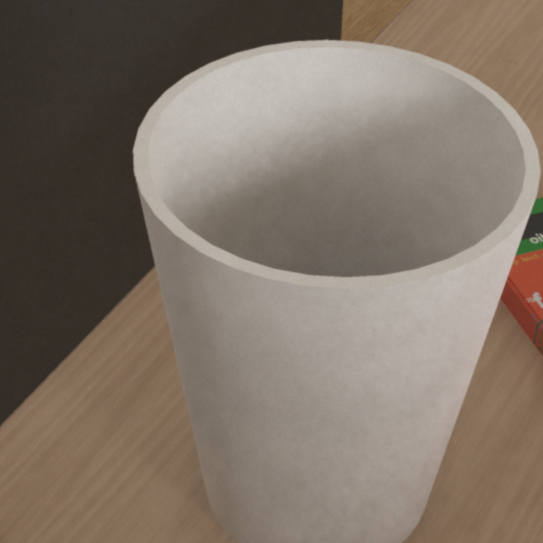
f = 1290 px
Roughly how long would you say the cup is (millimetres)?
122 millimeters
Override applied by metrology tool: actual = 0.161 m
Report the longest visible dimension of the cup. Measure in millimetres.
161 millimeters
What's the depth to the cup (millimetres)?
332 millimeters
